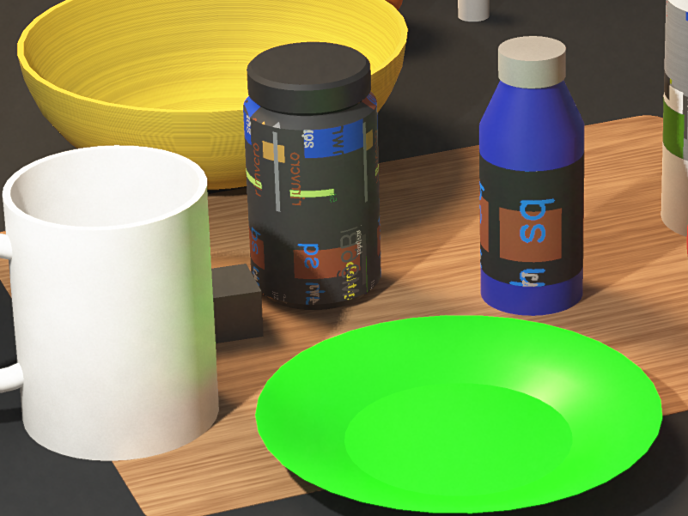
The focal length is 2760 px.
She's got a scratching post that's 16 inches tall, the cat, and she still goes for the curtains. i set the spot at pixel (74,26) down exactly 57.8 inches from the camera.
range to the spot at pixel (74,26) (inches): 57.8
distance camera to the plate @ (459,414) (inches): 46.3
